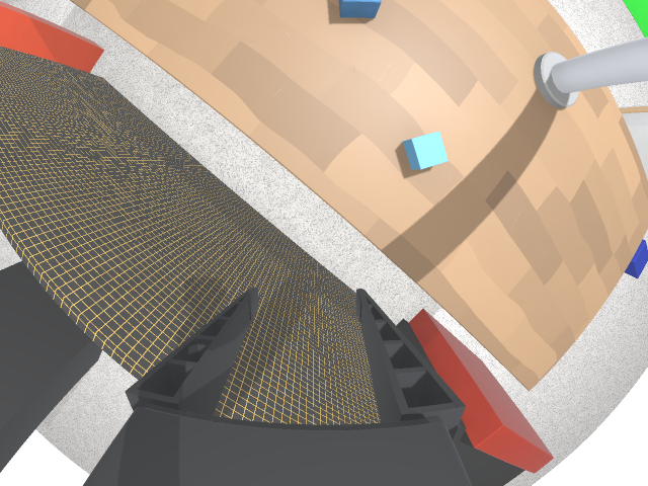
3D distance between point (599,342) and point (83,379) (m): 4.115
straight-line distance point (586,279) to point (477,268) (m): 0.279
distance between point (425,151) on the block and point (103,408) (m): 2.661
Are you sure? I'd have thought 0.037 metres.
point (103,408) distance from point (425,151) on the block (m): 2.661
